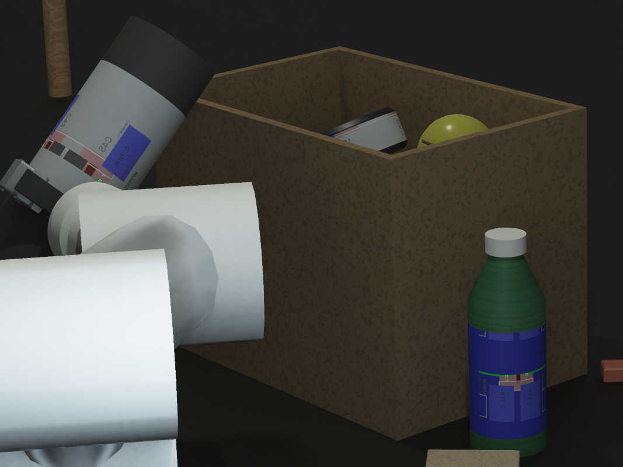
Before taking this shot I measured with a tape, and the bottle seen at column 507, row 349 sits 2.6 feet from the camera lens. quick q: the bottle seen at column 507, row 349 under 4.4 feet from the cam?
yes
